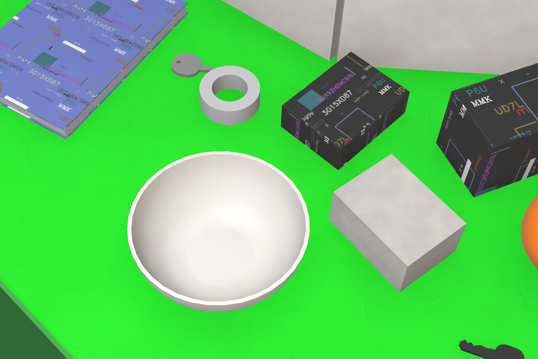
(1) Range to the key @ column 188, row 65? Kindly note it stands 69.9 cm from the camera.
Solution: 69.9 cm
